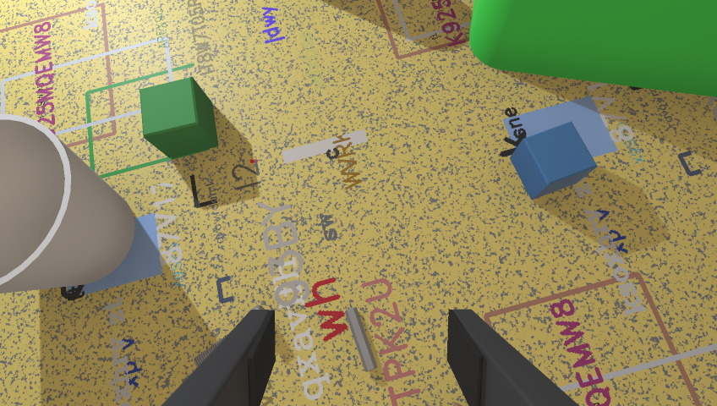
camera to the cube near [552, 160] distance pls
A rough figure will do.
Estimated at 23 centimeters.
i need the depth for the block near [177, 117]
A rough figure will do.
The camera is 25 centimeters from the block near [177, 117].
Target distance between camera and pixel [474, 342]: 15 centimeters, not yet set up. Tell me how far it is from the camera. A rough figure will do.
About 14 centimeters from the camera.
